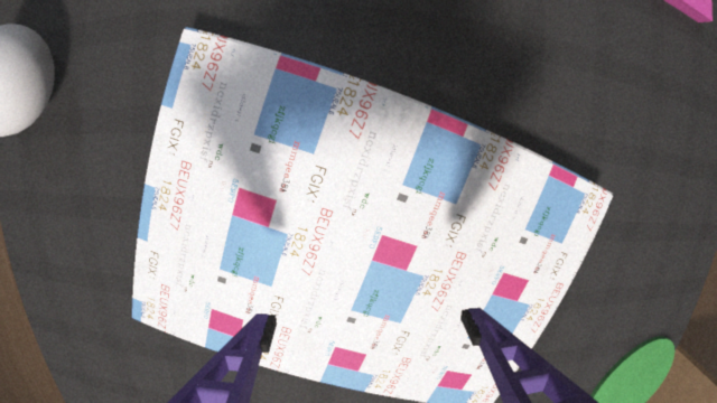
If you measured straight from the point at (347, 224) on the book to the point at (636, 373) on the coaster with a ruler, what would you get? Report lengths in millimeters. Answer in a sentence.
A straight line from the point at (347, 224) on the book to the point at (636, 373) on the coaster would be 258 mm long.

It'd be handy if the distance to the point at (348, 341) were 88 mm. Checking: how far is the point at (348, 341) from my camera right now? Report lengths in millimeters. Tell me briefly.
The depth of the point at (348, 341) is 156 mm.

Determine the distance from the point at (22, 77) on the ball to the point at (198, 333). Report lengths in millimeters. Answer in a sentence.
The straight-line distance between the point at (22, 77) on the ball and the point at (198, 333) is 140 mm.

